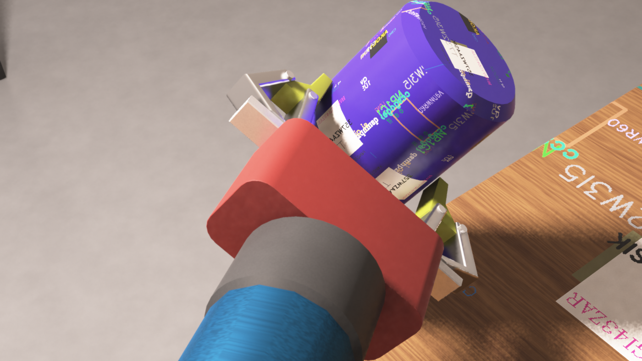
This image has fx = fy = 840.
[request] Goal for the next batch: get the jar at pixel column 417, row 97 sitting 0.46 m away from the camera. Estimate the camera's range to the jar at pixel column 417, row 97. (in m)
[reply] 0.386 m.
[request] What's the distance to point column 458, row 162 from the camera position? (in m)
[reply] 1.471 m.
